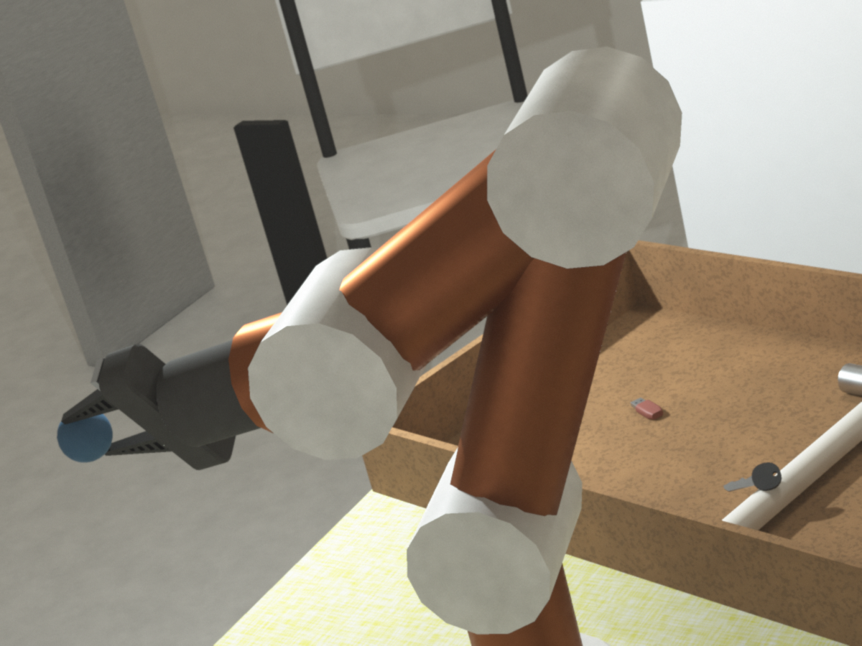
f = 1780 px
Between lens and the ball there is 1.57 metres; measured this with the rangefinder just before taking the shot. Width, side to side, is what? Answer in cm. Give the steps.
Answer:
Depth ≈ 157.0 cm (from the question)
Edge pixels: (59, 445), (112, 435)
Apparent size = √((112 - 59)² + (445 - 435)²) = 54 px
Real size = depth × apparent size / focal length = 157.0 × 54 / 1780 = 4.8 cm
